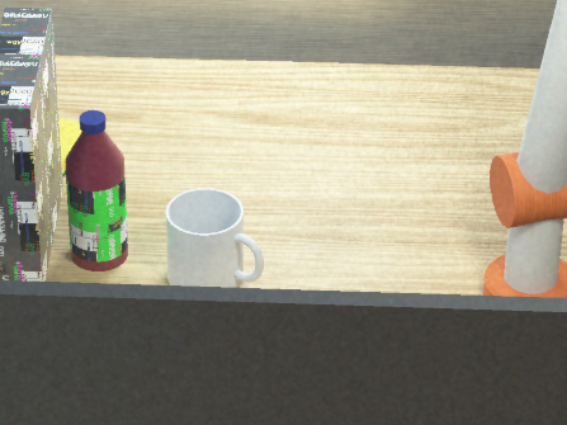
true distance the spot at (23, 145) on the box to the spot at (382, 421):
2 ft.
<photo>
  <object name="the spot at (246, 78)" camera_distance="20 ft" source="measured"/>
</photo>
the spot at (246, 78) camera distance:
20 ft.
